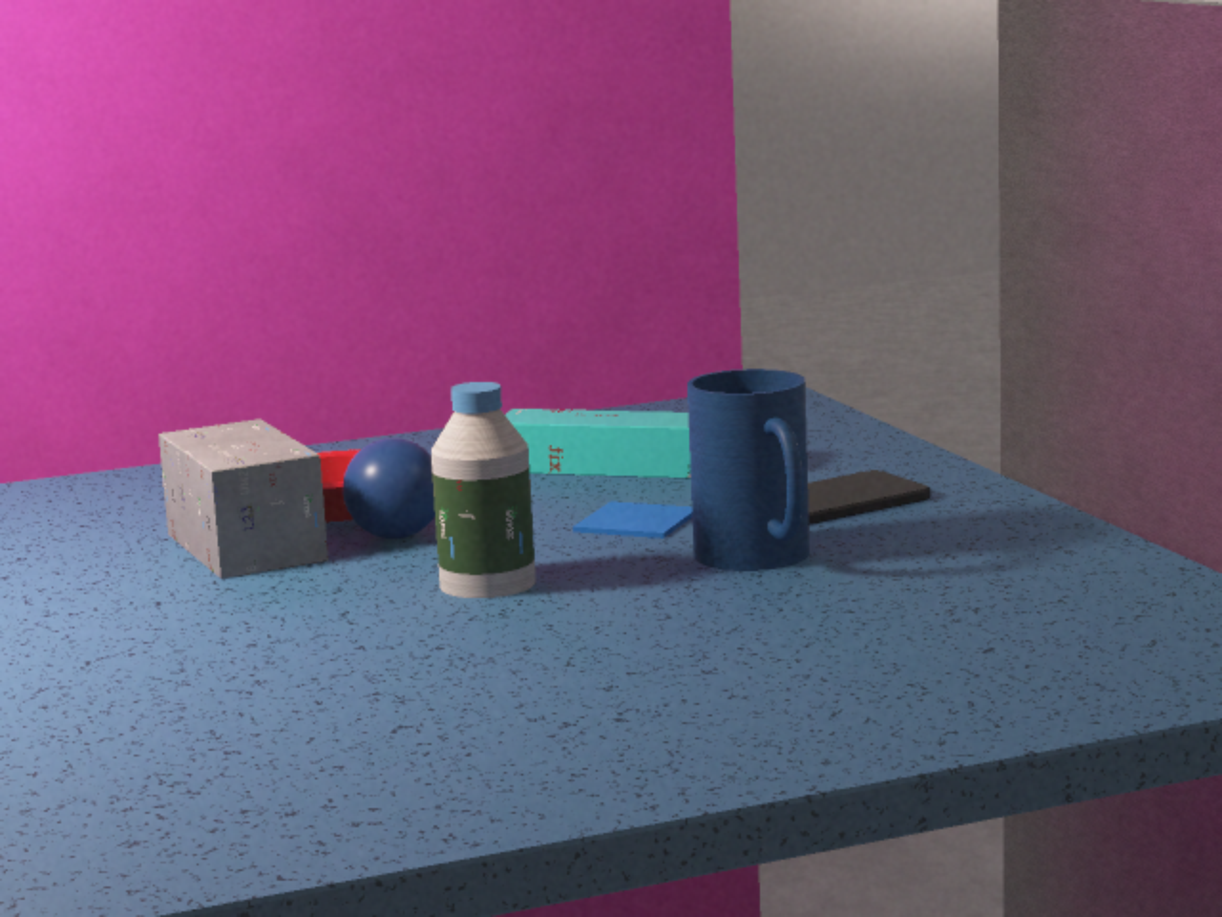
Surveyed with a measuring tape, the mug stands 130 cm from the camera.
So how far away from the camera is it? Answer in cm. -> 130 cm
